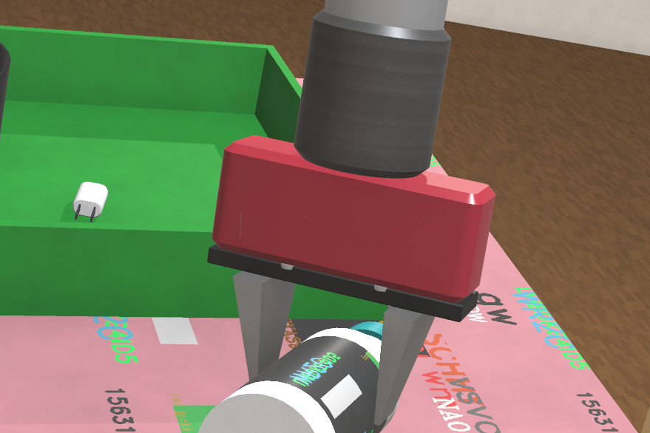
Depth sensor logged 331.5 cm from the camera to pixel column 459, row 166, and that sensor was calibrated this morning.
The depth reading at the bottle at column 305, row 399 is 42.5 cm.
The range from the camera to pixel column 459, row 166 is 331.5 cm.
